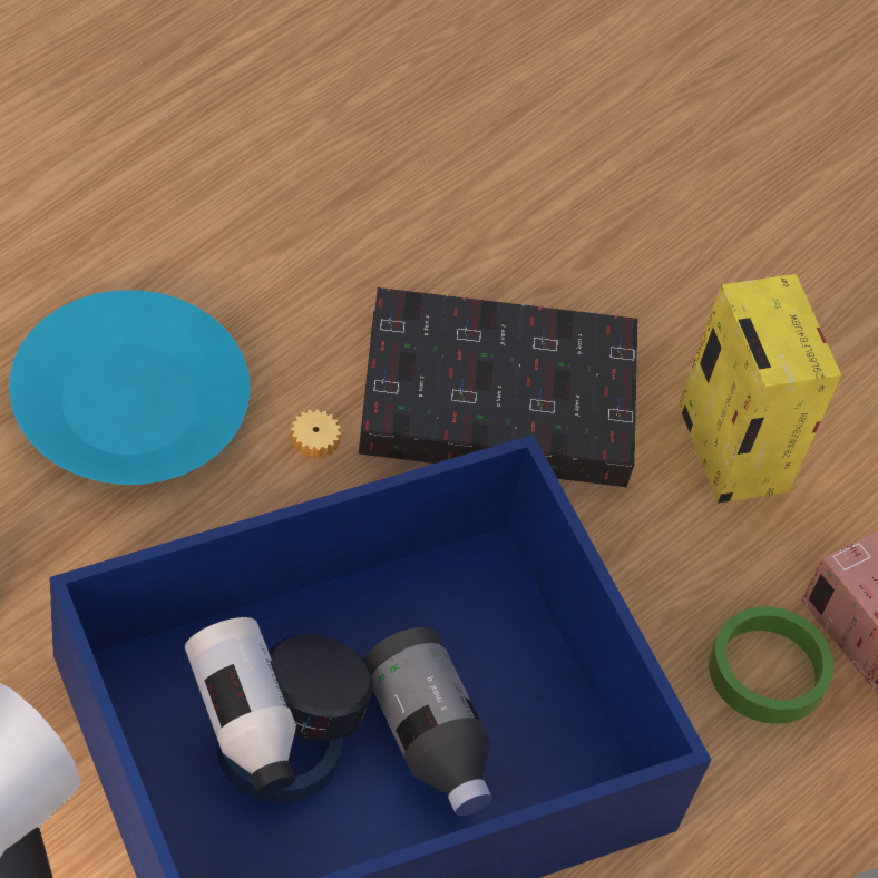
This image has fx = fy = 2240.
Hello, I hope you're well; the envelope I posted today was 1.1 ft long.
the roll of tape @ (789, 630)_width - 0.3 ft
